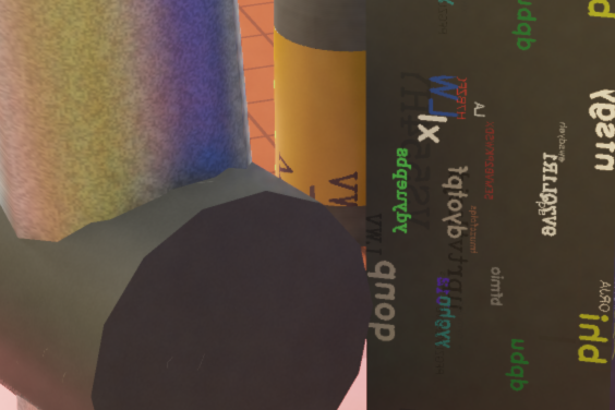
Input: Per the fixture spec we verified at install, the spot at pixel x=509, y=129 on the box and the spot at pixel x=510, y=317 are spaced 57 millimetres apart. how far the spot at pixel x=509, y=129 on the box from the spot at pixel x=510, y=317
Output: 57 millimetres
